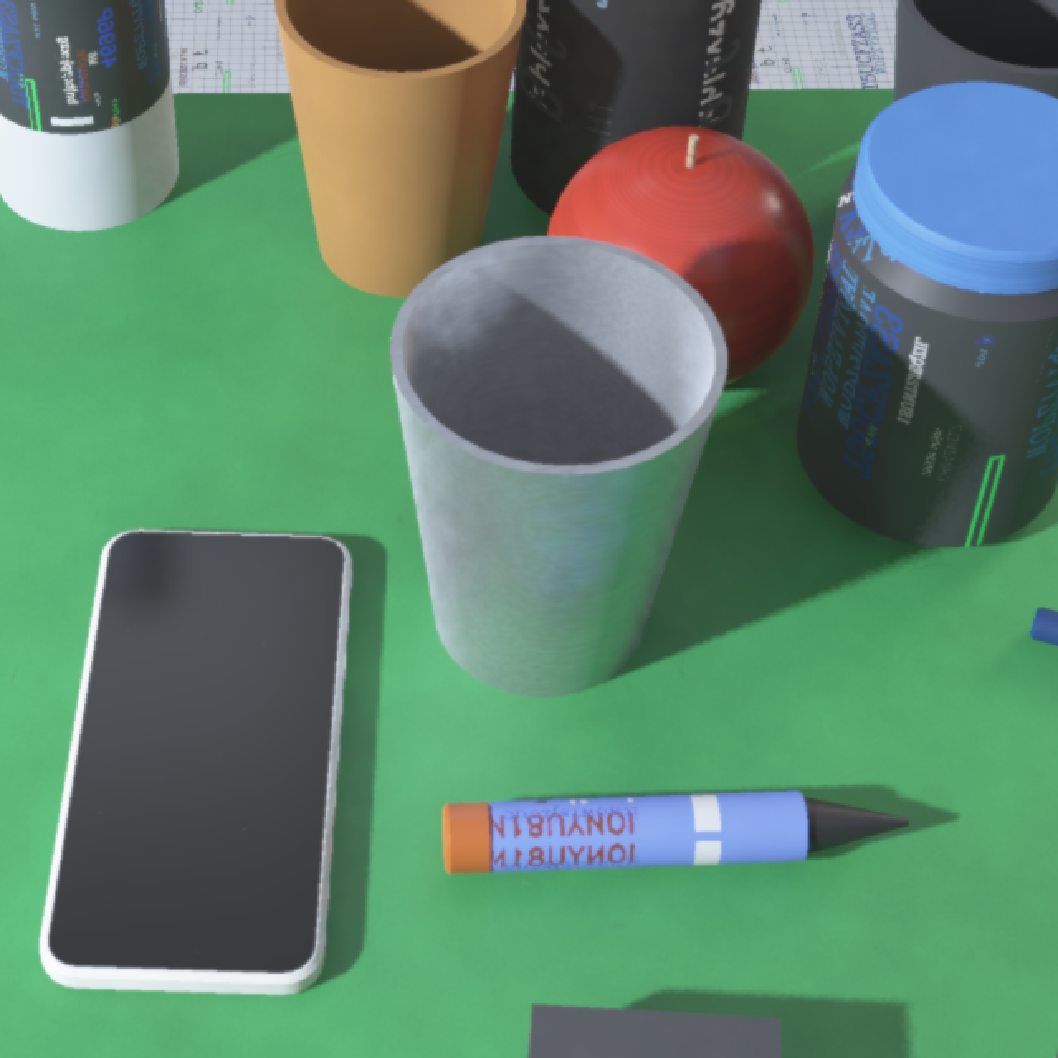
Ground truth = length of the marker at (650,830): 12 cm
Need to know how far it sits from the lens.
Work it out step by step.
Actual span ≈ 12.0 cm (given)
Edges: (443, 838), (907, 821)
Apparent span = √((907 − 443)² + (838 − 821)²) = 464 px
Focal length ≈ 2440 px
Distance = focal length × actual span ÷ apparent span = 2440 × 12.0 ÷ 464 = 63.1 cm
